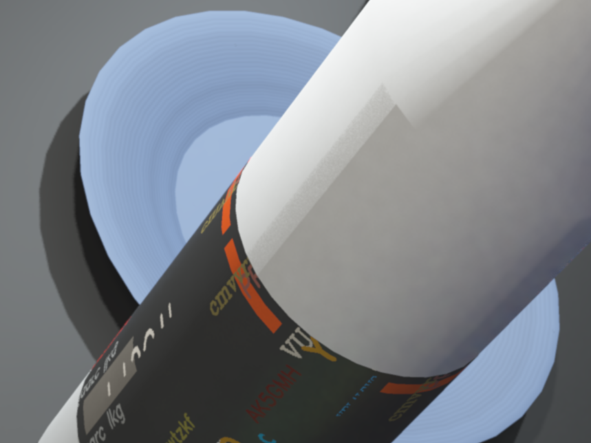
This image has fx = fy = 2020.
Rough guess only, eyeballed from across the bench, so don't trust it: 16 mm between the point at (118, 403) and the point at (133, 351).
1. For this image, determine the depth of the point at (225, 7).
878 mm.
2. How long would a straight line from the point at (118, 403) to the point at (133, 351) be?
18 mm.
